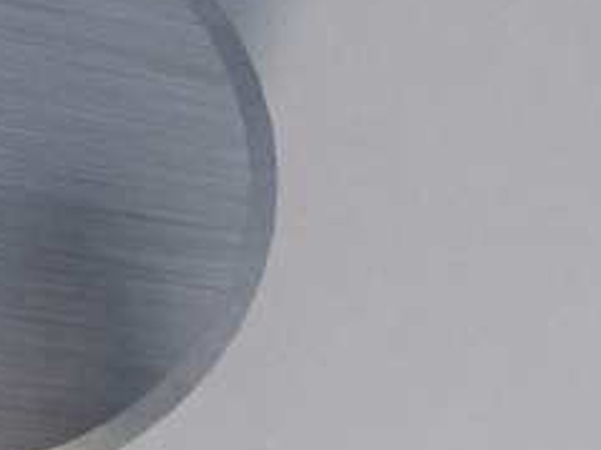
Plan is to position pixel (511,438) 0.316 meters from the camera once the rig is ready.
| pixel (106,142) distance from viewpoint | 0.137 meters |
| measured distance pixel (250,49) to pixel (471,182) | 0.057 meters |
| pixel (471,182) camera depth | 0.26 meters |
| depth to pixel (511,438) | 0.26 meters |
